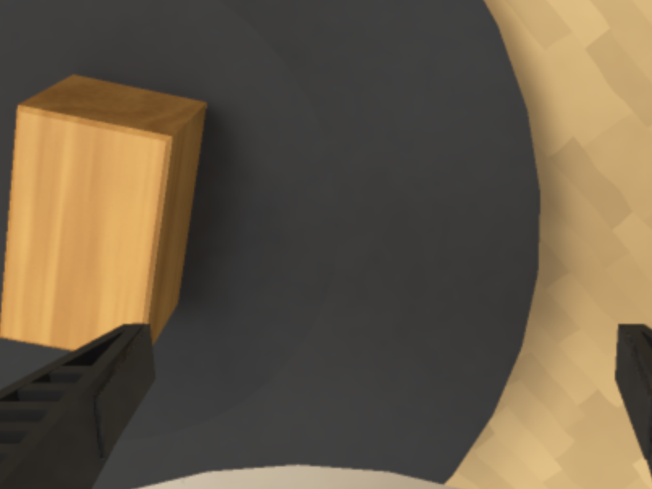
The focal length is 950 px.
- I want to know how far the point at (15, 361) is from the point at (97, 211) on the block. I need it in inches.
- 3.2 in
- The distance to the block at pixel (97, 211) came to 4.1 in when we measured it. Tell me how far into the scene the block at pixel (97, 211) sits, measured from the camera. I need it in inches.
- 4.1 in
